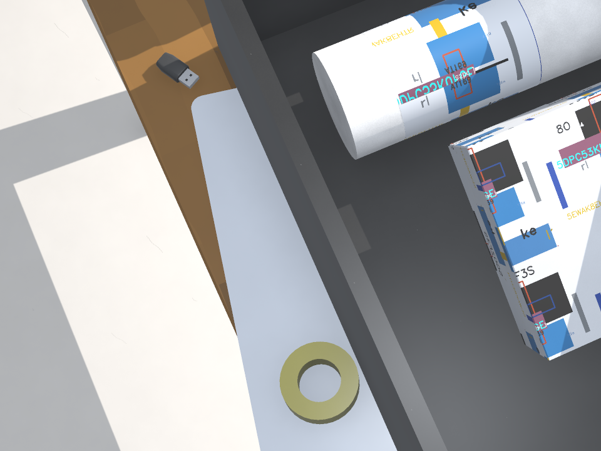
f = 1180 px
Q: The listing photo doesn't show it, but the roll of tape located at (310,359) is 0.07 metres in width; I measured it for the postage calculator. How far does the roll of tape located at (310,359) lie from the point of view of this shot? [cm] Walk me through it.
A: Physical span = 7.0 cm (your figure)
Opposite edges: (280, 382), (359, 382)
Span in the image = 359 - 280 = 79 px
Depth = focal length · physical span / span in the image = 1180 · 7.0 / 79 = 104.6 cm
